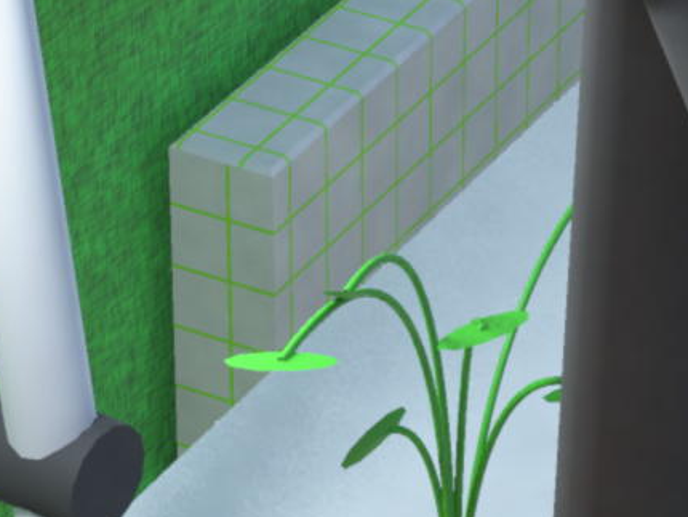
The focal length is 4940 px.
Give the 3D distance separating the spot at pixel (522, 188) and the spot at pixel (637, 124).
3.9 ft.
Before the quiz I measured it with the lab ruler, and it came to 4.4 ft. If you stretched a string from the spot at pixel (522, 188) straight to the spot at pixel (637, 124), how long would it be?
4.4 ft.
